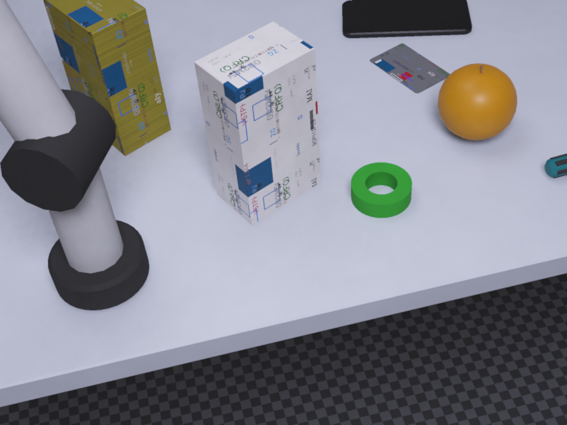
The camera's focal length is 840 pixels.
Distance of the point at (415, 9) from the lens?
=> 106.4 centimeters.
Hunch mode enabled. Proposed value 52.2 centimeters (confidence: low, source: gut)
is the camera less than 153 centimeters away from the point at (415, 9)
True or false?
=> True.
